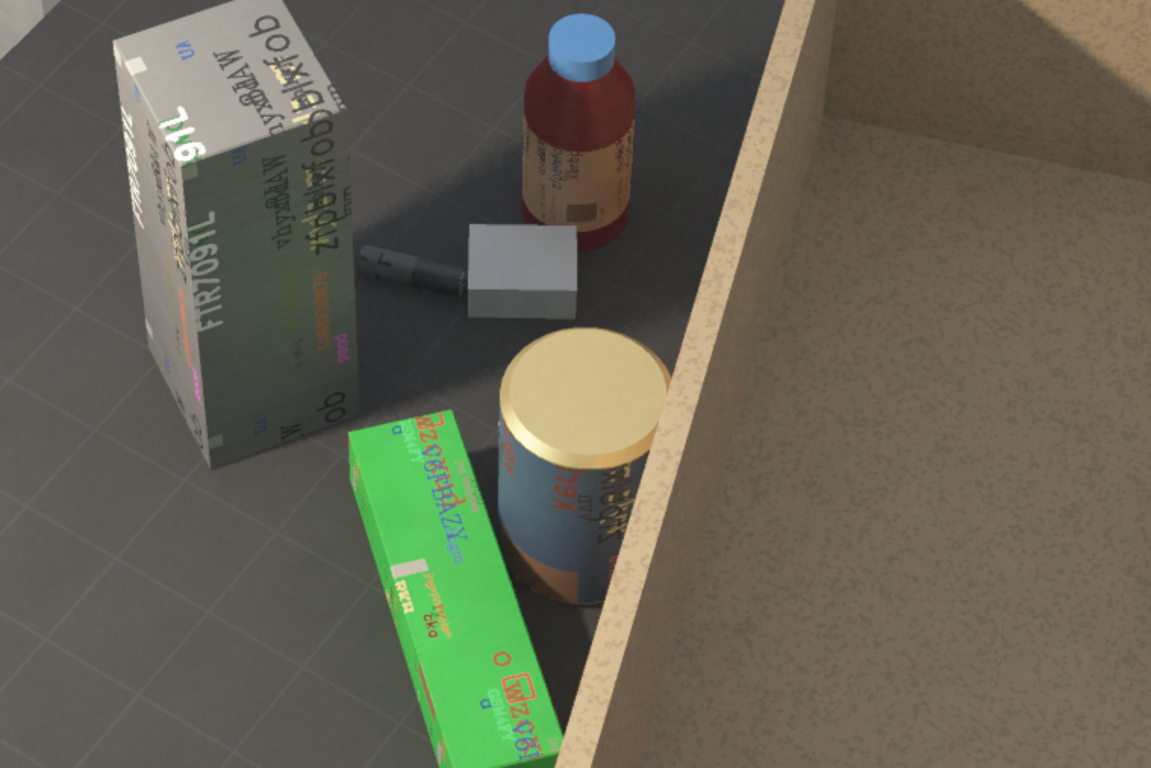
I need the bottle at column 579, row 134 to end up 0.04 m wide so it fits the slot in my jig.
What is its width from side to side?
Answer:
About 0.05 m.
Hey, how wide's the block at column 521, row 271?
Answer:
About 0.05 m.
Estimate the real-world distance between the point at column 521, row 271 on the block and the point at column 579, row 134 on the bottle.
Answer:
About 0.07 m.
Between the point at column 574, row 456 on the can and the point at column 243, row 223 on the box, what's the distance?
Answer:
About 0.17 m.
